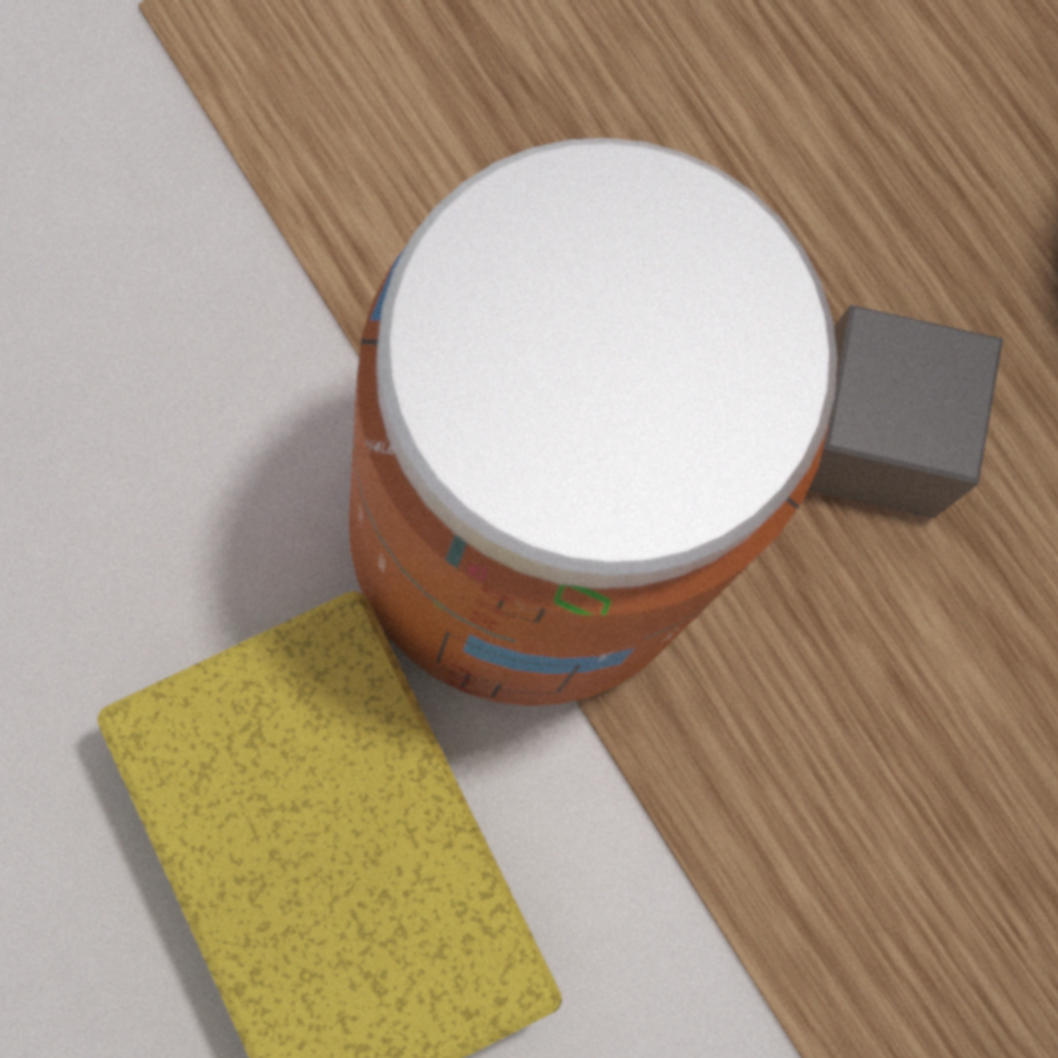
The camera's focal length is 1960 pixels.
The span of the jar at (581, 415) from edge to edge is 3.2 inches.
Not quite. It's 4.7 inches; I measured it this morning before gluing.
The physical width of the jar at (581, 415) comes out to 4.7 inches.
